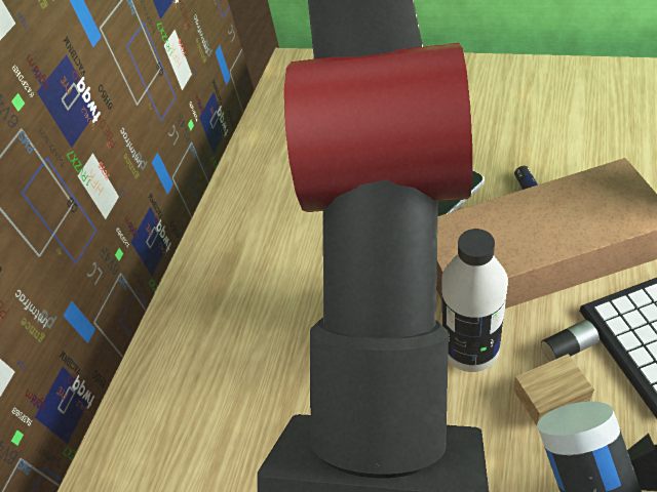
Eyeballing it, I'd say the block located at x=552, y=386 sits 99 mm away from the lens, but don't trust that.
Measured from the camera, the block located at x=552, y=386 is 599 mm away.
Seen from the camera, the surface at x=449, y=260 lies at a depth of 668 mm.
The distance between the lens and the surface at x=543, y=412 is 586 mm.
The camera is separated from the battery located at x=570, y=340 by 629 mm.
